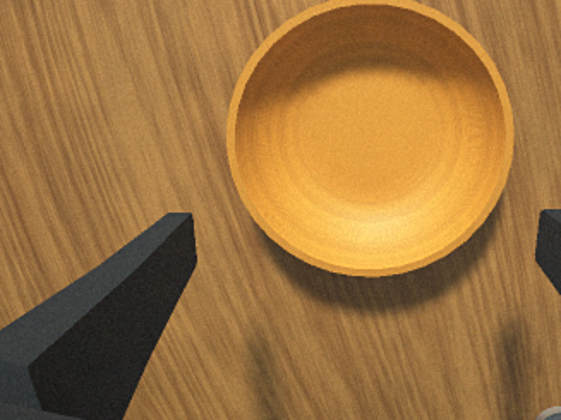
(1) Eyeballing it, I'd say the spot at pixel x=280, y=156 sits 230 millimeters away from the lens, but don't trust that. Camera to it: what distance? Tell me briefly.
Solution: The spot at pixel x=280, y=156 sits 191 millimeters from the camera.
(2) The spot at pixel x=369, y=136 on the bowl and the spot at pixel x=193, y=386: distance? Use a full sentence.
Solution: Measured point to point, the spot at pixel x=369, y=136 on the bowl and the spot at pixel x=193, y=386 are 149 millimeters apart.
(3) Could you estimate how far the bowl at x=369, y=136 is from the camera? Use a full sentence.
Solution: Seen from the camera, the bowl at x=369, y=136 lies at a depth of 188 millimeters.
